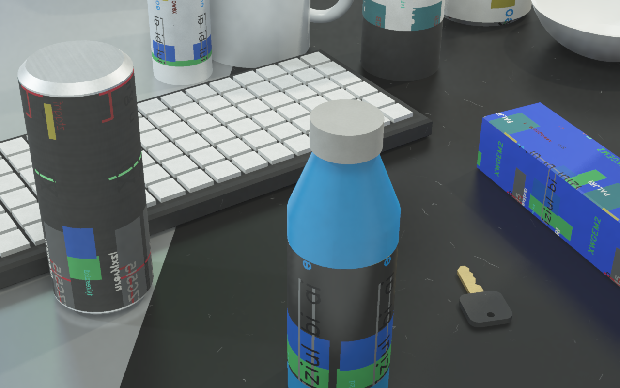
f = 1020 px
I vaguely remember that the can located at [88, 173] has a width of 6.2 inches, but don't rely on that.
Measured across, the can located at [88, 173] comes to 2 inches.
